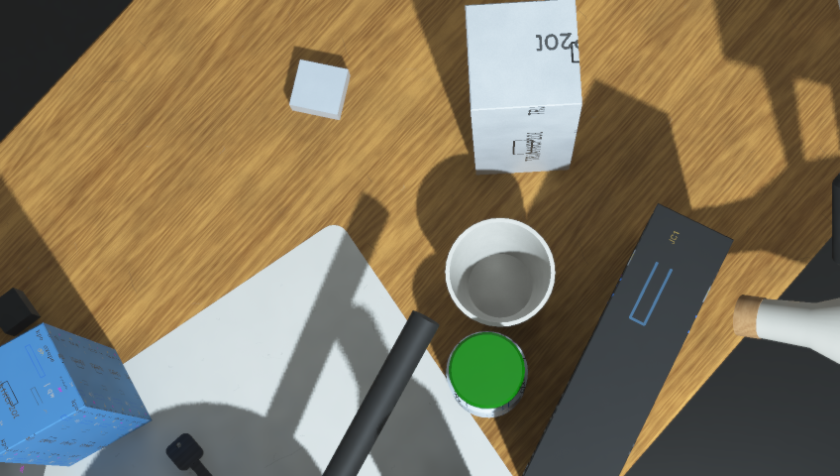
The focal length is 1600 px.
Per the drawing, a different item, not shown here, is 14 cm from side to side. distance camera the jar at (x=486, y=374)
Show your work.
Physical span ≈ 5.8 cm
Opposite edges: (447, 374), (527, 374)
Span in pixels = 527 - 447 = 80 px
Distance from the camera = focal length * physical span / span in pixels = 1600 * 5.8 / 80 = 116.0 cm
